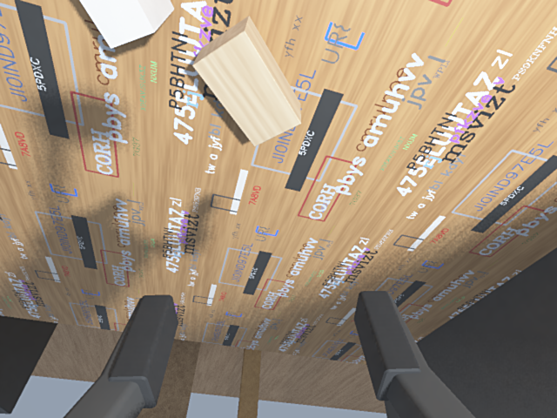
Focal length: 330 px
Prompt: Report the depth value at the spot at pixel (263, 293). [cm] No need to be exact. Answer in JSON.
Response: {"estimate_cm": 55}

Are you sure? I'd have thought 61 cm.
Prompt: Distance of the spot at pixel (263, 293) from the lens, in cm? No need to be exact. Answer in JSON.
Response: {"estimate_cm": 55}

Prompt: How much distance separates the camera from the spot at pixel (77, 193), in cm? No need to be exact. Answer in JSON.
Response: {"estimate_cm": 40}

